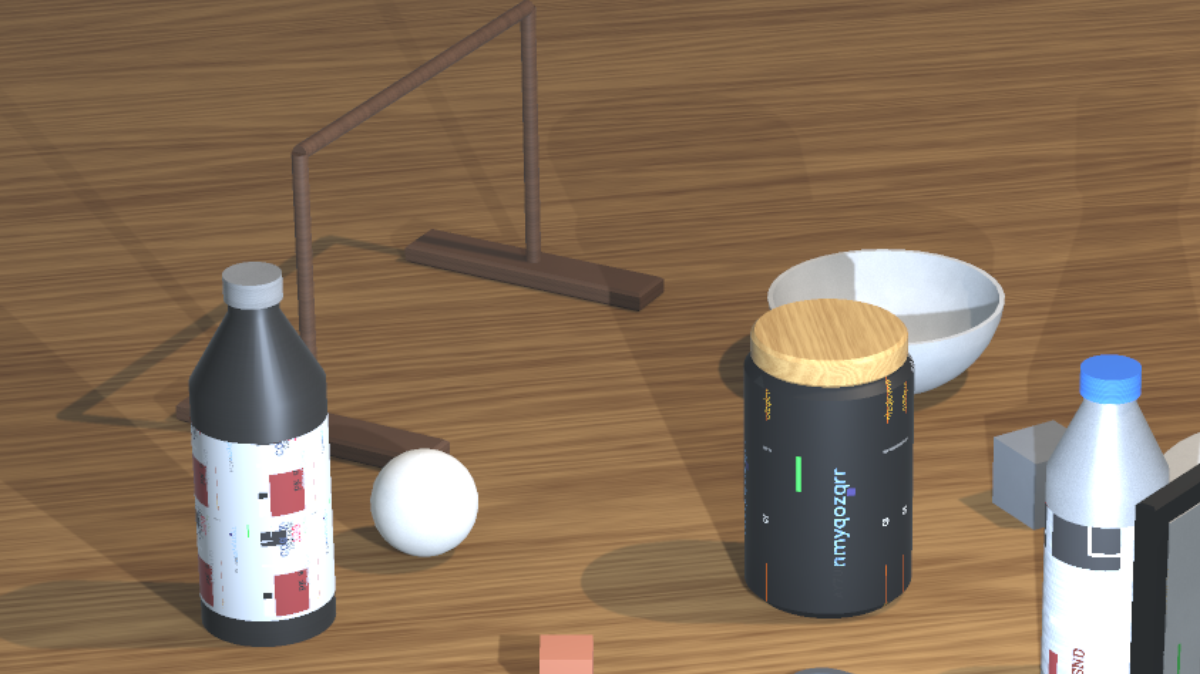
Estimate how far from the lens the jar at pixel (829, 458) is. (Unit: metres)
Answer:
2.56 m.
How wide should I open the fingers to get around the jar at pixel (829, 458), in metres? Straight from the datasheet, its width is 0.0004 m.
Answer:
That 0.0004 m doesn't fit this picture. I'd estimate 0.09 m.
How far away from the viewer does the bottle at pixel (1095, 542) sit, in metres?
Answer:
2.47 m.
